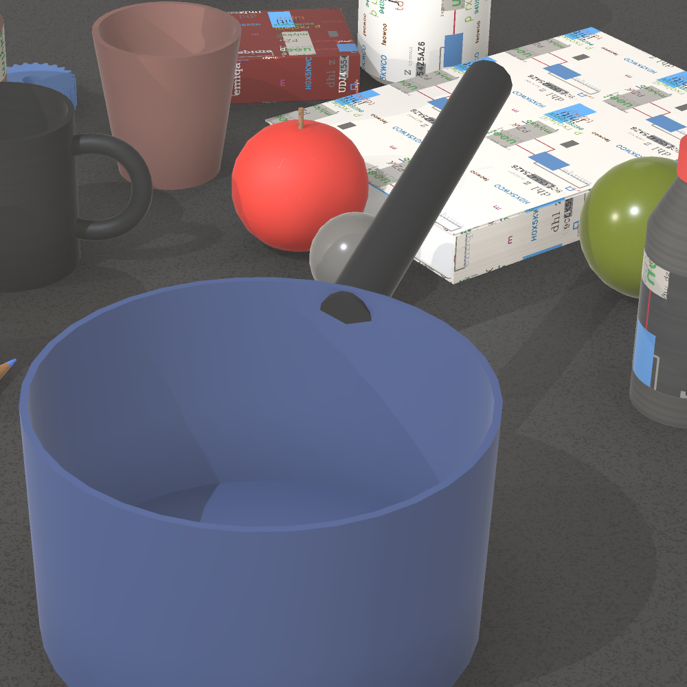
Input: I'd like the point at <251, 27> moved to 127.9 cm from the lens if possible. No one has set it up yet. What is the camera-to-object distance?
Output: The point at <251, 27> has a depth from the camera of 123.7 cm.
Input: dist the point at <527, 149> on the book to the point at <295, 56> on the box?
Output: Measured point to point, the point at <527, 149> on the book and the point at <295, 56> on the box are 16.5 cm apart.
